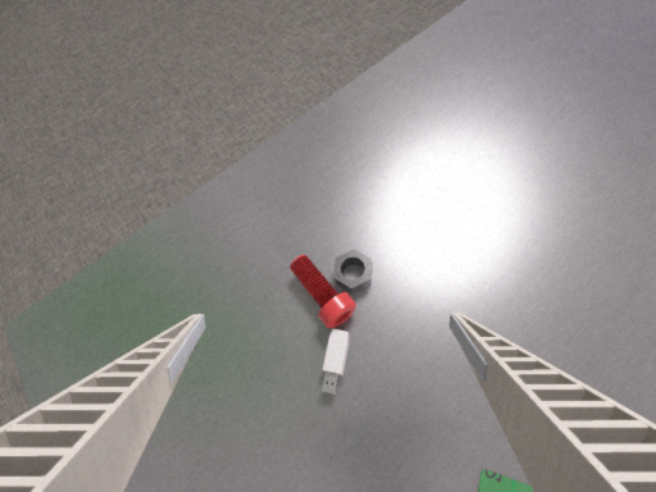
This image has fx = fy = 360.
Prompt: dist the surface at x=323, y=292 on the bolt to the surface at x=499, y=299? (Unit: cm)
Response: 11.8

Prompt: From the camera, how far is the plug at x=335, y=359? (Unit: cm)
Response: 22.5

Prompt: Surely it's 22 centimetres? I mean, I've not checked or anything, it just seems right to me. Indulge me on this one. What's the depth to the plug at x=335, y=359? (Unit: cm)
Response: 22.5

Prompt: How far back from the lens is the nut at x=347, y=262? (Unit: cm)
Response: 25.8

